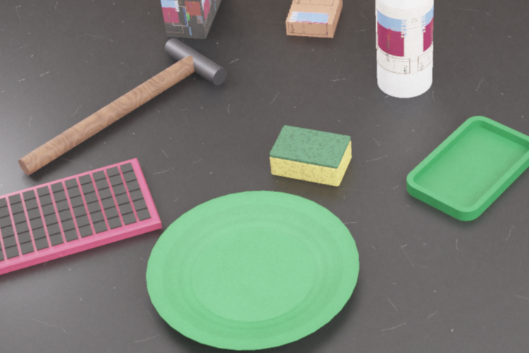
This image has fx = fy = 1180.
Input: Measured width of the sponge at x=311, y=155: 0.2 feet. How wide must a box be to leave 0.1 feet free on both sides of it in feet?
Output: 0.4 feet.
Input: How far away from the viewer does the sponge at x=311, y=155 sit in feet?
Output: 4.5 feet.
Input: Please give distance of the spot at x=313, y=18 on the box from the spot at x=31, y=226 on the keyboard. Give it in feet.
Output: 1.6 feet.
